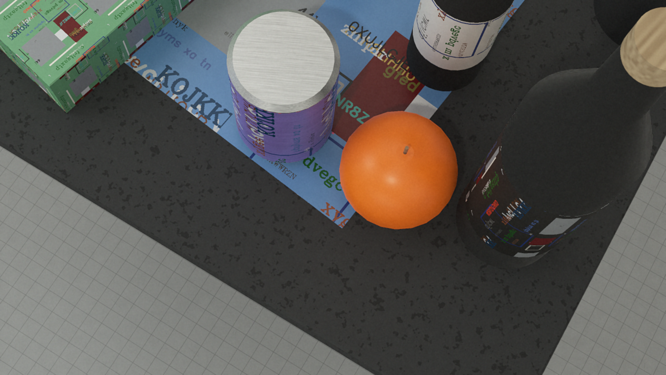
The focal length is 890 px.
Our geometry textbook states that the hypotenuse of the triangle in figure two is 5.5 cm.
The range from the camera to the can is 57.2 cm.
